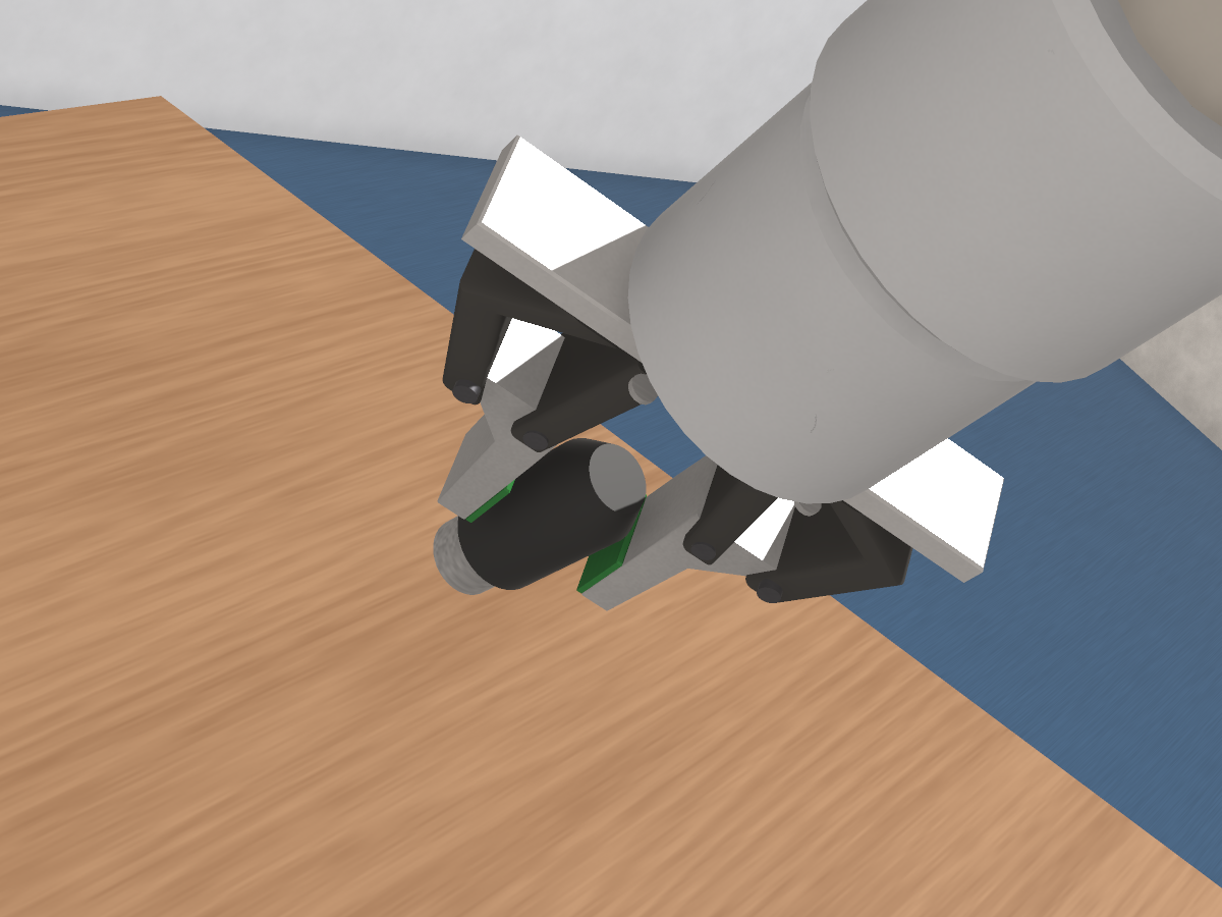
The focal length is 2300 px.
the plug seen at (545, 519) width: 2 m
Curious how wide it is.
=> Roughly 2 cm. The 2 m figure must have the wrong number or unit.
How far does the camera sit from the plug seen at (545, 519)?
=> 42 cm
